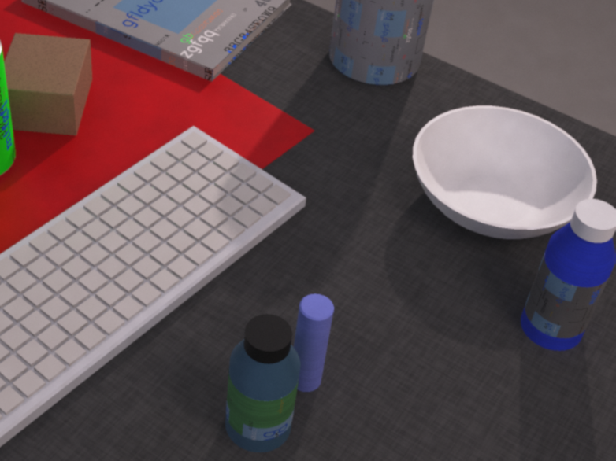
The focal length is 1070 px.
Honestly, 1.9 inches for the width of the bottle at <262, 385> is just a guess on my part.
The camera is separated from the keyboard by 31.2 inches.
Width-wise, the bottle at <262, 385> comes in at 1.7 inches.
